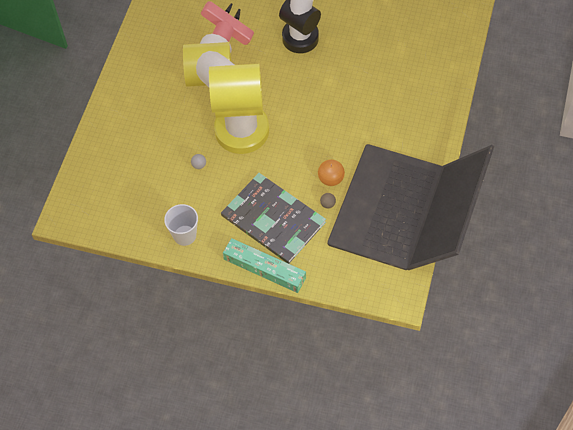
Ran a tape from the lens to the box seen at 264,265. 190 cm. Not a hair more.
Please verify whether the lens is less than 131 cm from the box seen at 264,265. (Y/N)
N
